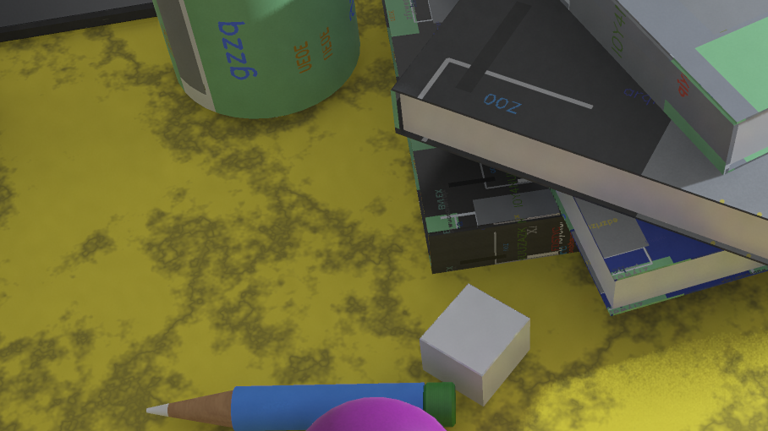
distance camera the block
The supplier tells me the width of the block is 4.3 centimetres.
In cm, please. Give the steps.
Real span: about 4.3 cm (from the question)
Opposite edges: (440, 315), (511, 371)
Span in pixels = sqrt((511 - 440)^2 + (371 - 315)^2) = 90 px
Focal length: about 1160 px
Distance = focal length * real span / span in pixels = 1160 * 4.3 / 90 = 55.4 cm
